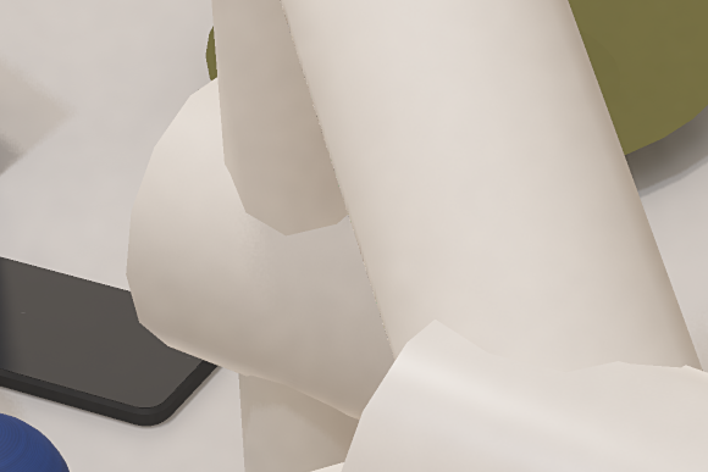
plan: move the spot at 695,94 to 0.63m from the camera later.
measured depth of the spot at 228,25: 0.95m
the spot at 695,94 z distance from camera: 1.37m
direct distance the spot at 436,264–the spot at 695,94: 0.59m
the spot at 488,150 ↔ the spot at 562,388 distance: 0.07m
